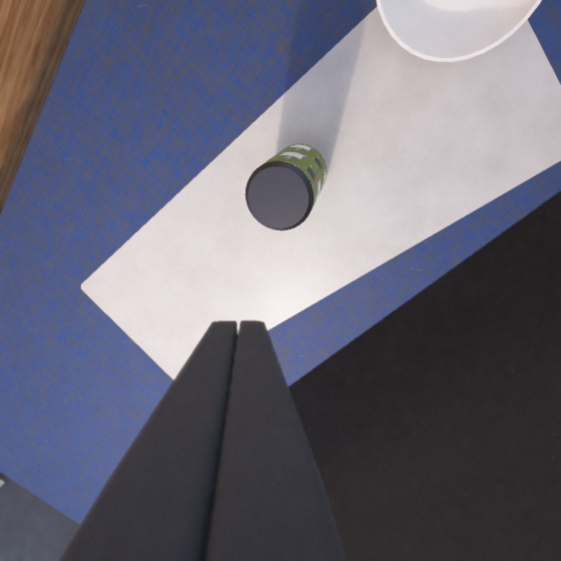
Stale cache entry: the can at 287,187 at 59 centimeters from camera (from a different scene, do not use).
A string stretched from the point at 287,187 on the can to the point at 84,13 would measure 32.7 centimeters.
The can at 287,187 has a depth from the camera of 33.8 centimeters.
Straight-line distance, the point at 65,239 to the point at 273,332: 35.5 centimeters.
